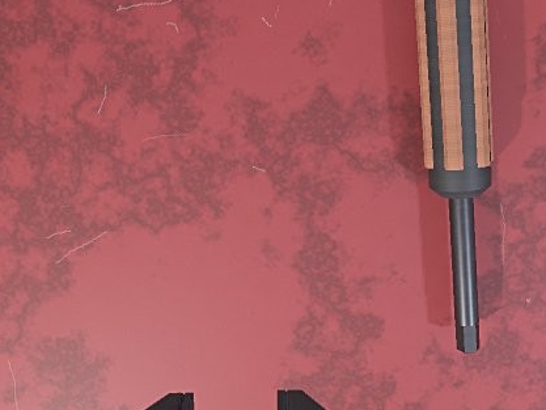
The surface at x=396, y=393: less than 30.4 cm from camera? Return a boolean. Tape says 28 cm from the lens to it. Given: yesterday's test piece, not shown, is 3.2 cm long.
True.
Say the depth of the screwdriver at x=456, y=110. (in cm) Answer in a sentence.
Along the camera's viewing axis, the screwdriver at x=456, y=110 is 23 cm out.
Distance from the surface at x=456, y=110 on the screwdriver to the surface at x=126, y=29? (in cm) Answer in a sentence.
In the real scene, the surface at x=456, y=110 on the screwdriver and the surface at x=126, y=29 are separated by 12.2 cm, point to point.
